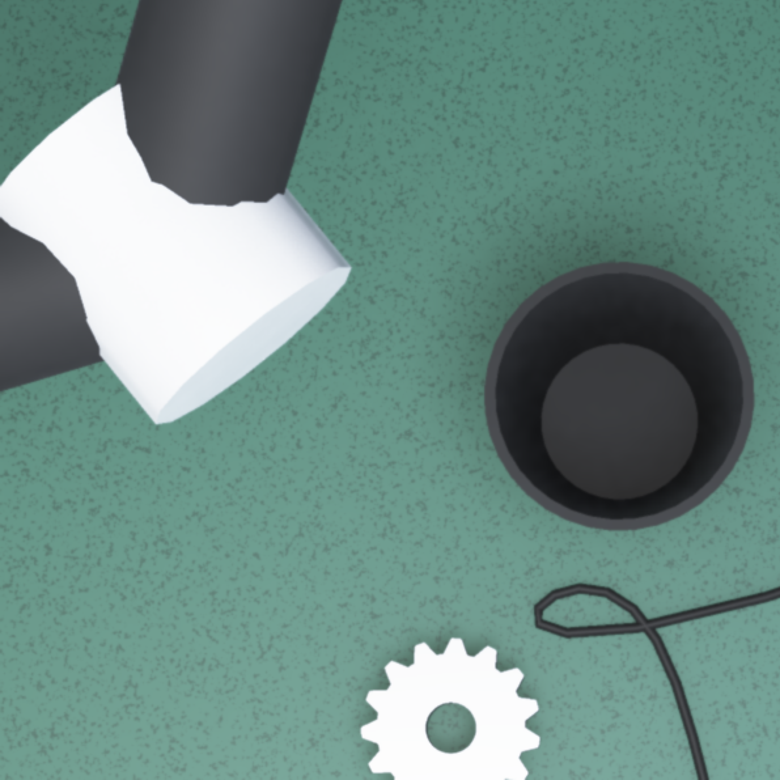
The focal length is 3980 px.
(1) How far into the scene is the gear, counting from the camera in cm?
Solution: 110.6
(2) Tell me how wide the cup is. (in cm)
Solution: 7.1
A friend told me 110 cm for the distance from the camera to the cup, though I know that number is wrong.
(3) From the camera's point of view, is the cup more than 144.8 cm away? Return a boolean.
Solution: false
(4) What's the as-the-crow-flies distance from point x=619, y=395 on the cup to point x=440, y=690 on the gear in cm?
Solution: 9.8
